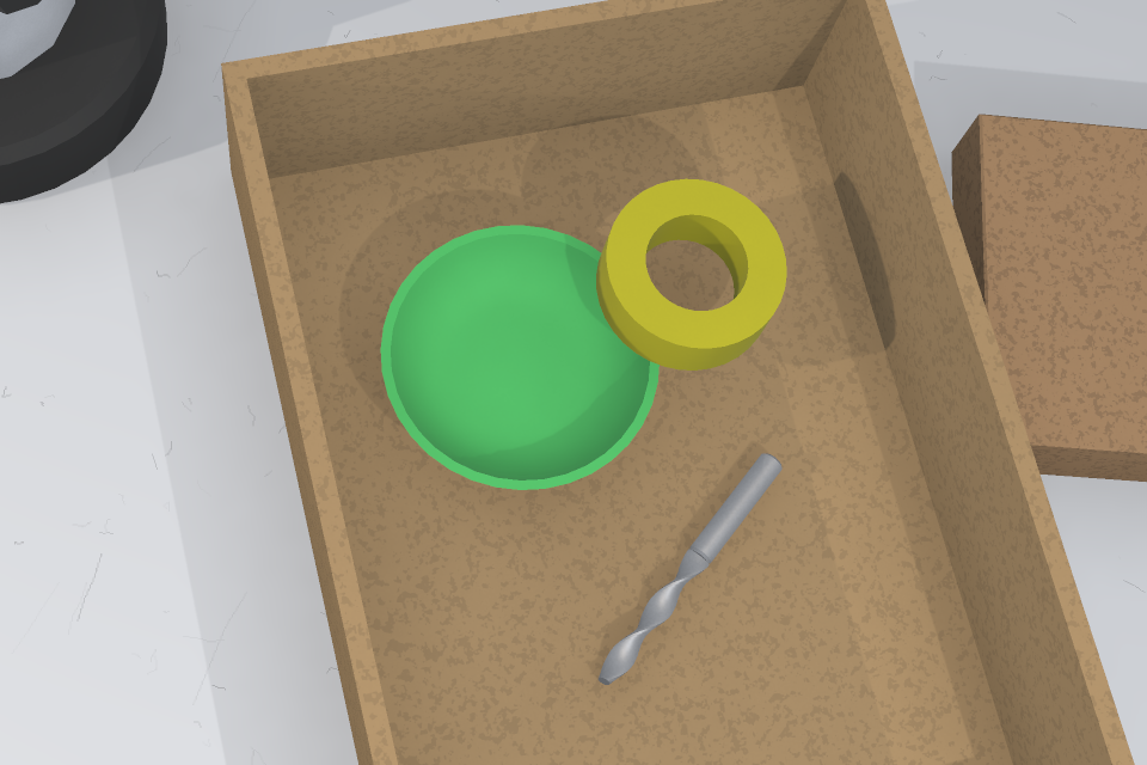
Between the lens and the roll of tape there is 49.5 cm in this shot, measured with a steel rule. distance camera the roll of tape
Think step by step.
Depth = 49.5 cm (from the question)
There's nothing to calculate: the depth is 49.5 cm.
